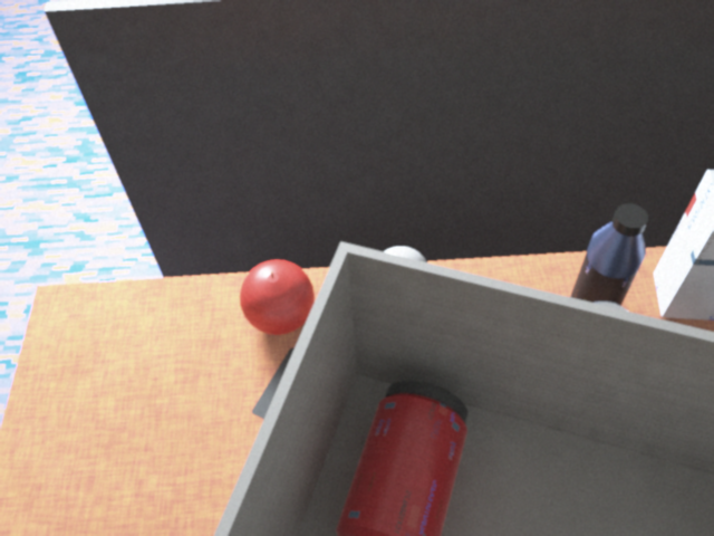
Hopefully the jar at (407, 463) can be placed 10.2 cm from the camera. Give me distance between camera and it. 61.1 cm
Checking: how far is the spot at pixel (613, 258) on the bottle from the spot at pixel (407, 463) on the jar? 28.4 cm
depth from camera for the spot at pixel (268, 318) 74.6 cm
